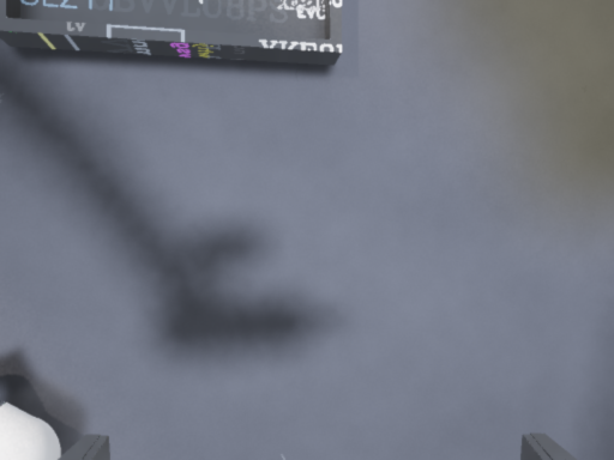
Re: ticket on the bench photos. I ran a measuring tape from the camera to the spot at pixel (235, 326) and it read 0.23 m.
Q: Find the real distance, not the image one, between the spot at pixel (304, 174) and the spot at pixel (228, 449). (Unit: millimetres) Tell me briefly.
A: 143 mm
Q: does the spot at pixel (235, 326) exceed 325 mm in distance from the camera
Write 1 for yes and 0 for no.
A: 0
